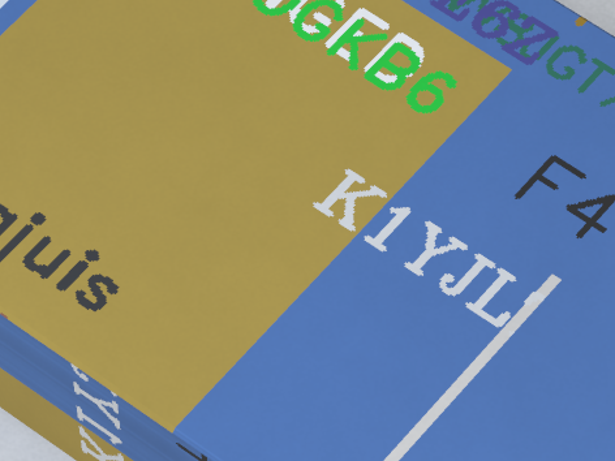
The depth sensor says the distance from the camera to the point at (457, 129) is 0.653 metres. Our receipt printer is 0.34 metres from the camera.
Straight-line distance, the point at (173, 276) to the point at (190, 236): 0.008 metres.
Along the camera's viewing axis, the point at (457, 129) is 0.653 metres out.
